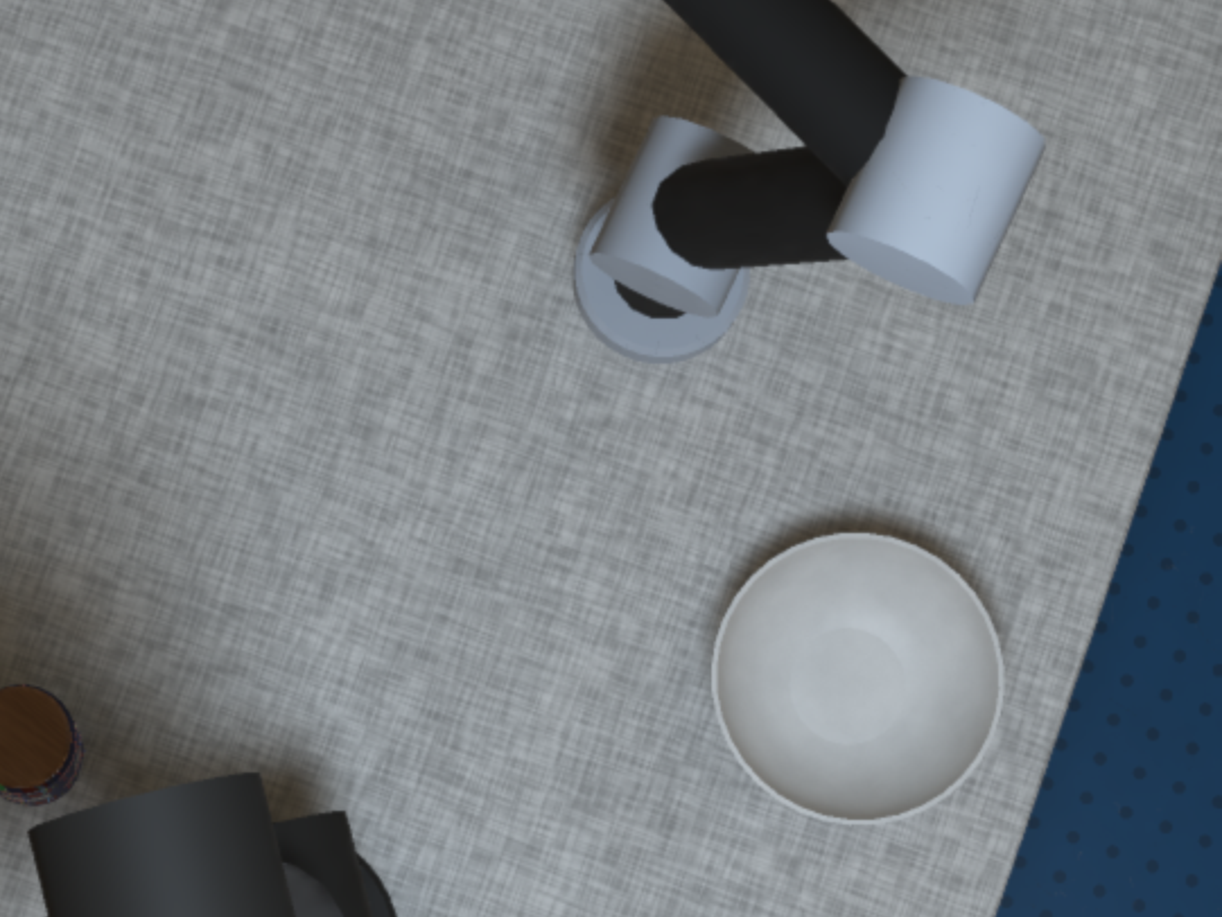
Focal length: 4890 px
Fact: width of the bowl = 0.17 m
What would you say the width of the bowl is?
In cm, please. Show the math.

Actual size ≈ 17.0 cm (your figure)
No estimate is needed, so the answer is 17.0 cm.
